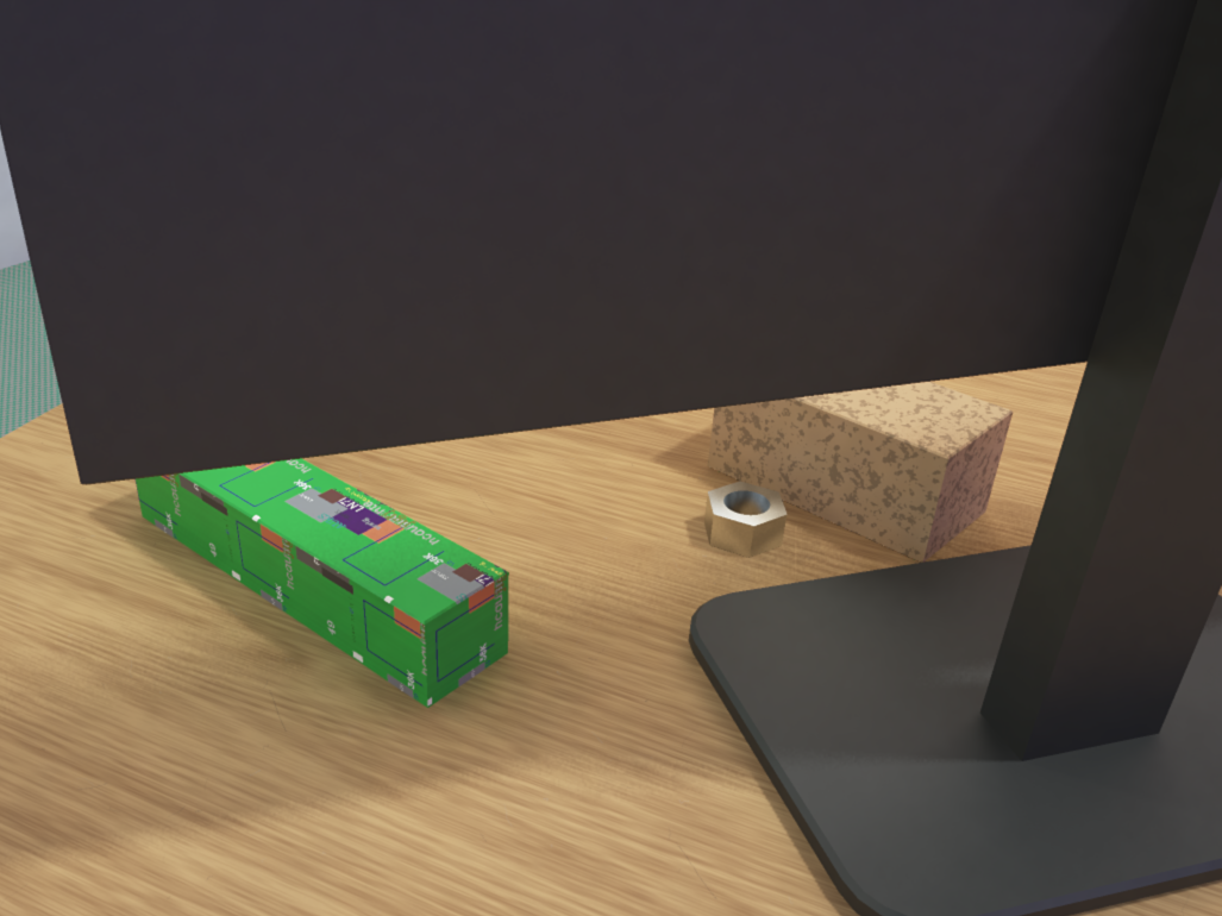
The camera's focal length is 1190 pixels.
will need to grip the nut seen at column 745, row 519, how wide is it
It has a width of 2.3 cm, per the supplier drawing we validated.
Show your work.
True size = 2.3 cm (given)
There's nothing to calculate: the width is 2.3 cm.
